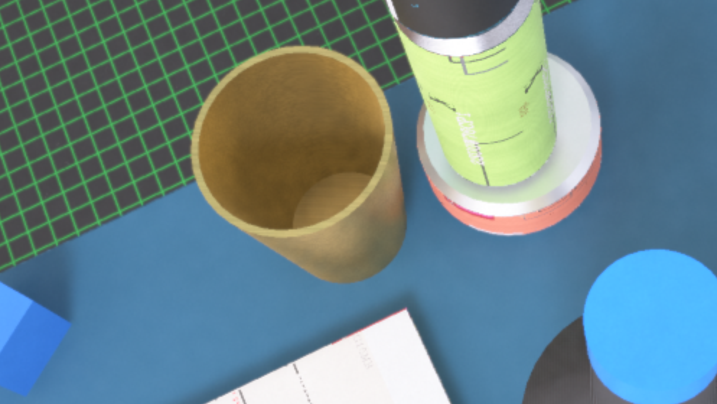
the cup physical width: 82 mm
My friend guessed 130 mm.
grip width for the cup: 82 mm
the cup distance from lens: 579 mm
